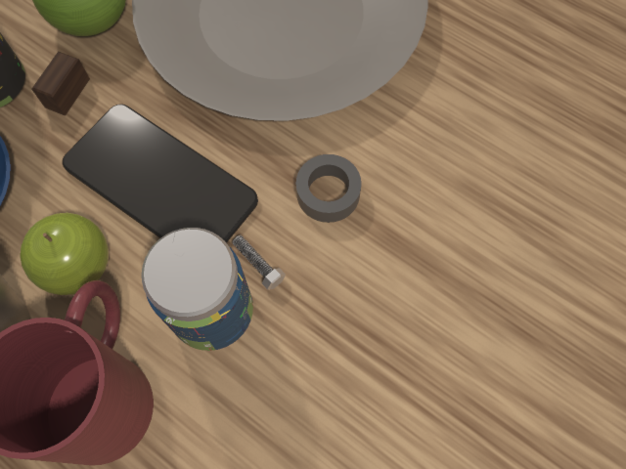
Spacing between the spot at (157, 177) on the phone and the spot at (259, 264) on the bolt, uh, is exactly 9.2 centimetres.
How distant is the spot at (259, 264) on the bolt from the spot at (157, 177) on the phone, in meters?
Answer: 0.092 m.
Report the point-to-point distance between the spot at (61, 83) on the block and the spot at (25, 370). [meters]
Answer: 0.196 m.
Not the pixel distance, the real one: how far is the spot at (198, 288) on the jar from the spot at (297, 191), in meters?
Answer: 0.114 m.
